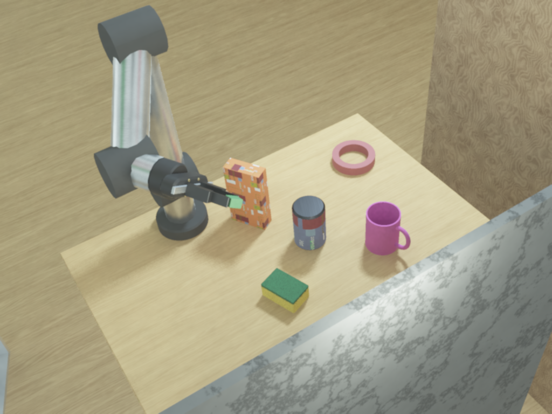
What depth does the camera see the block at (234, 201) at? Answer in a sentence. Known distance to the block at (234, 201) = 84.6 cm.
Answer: In camera coordinates, the block at (234, 201) has a depth of 84.6 cm.
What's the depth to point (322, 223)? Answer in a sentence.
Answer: Point (322, 223) sits 106.1 cm from the camera.
